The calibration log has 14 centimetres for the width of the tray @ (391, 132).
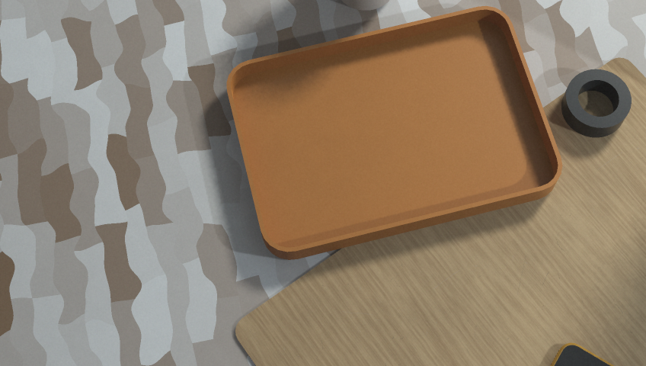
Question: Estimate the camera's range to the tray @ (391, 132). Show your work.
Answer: True size ≈ 14.0 cm (from the question)
Edges: (370, 32), (419, 228)
Size in the image = √((419 − 370)² + (228 − 32)²) = 202 px
Focal length ≈ 1020 px
Depth = focal length × true size ÷ size in the image = 1020 × 14.0 ÷ 202 = 70.7 cm
